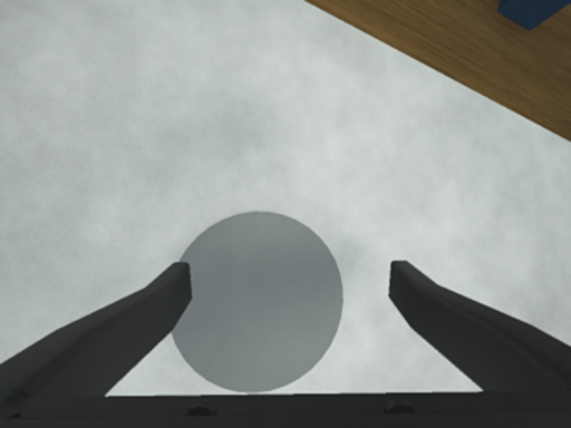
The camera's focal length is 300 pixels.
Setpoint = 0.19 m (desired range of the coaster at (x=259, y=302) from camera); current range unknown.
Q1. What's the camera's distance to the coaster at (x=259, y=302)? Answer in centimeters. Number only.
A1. 16.8

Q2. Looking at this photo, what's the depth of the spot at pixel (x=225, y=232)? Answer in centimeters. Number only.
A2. 16.8

